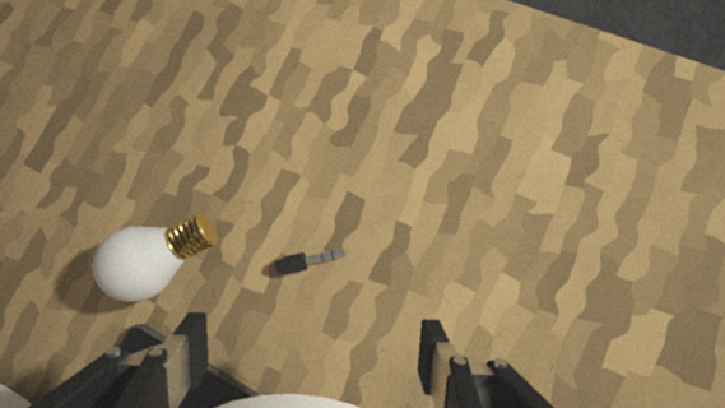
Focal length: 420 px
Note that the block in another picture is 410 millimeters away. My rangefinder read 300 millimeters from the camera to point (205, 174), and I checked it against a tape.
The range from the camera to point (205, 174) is 300 millimeters.
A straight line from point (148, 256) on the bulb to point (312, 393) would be 135 millimeters long.
